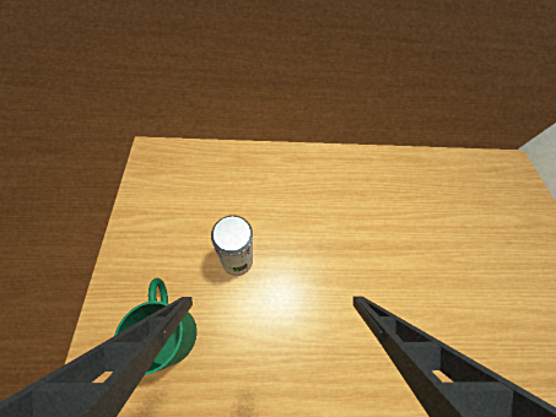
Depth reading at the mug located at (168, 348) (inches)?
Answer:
The range from the camera to the mug located at (168, 348) is 14.1 inches.
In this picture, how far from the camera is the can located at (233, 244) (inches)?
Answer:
Along the camera's viewing axis, the can located at (233, 244) is 12 inches out.
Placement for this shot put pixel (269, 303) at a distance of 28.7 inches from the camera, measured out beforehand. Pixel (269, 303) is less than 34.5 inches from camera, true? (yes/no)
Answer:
Yes.
